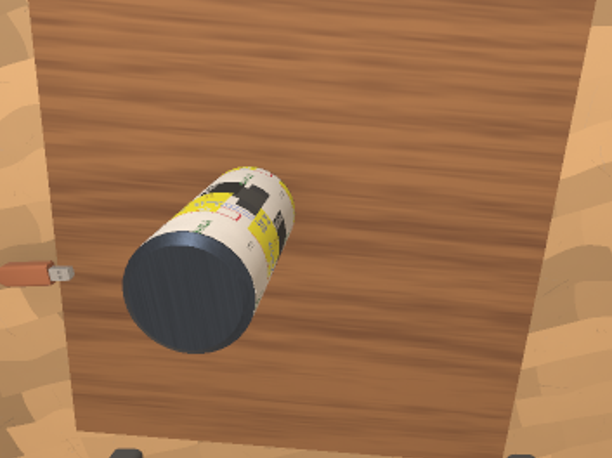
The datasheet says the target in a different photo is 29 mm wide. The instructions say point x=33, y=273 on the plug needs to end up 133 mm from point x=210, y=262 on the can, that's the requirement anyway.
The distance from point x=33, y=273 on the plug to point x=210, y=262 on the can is 199 mm.
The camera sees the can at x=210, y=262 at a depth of 229 mm.
